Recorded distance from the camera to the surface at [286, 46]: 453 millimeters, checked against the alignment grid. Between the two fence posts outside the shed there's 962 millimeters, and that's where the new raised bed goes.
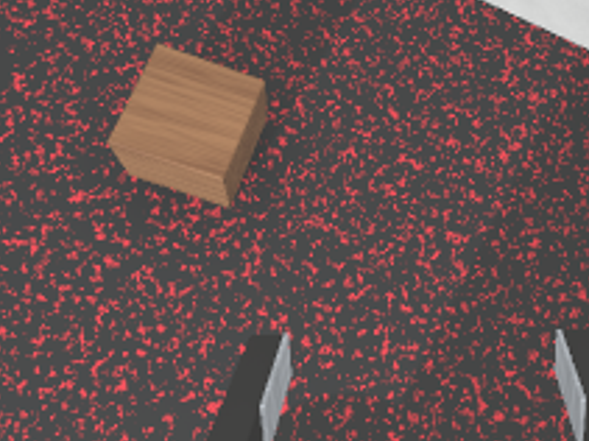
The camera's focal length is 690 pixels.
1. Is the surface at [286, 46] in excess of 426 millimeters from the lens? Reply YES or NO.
YES
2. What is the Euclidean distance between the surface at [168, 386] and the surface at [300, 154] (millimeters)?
150 millimeters
